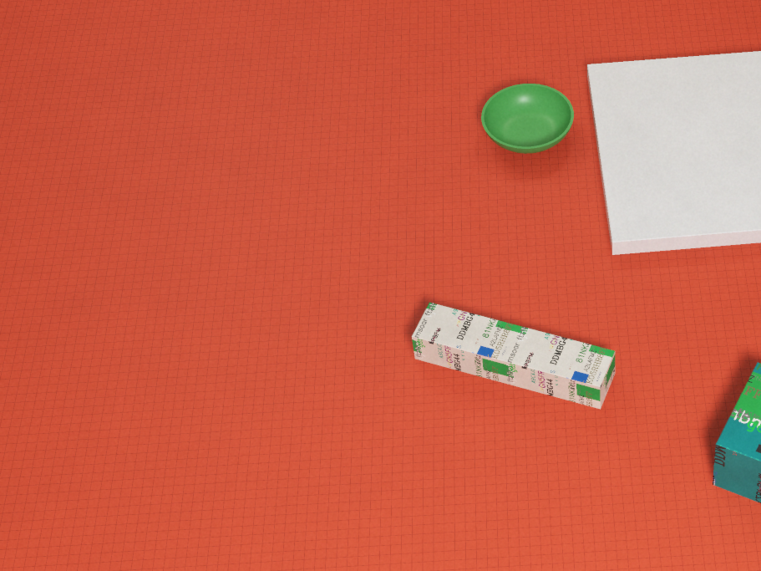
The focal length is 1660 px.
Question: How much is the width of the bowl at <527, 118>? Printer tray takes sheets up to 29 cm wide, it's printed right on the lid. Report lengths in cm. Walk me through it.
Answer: Depth ≈ 176.2 cm
Edge pixels: (481, 118), (573, 118)
Apparent size = 573 - 481 = 92 px
Actual size = depth · apparent size / focal length = 176.2 · 92 / 1660 = 9.8 cm
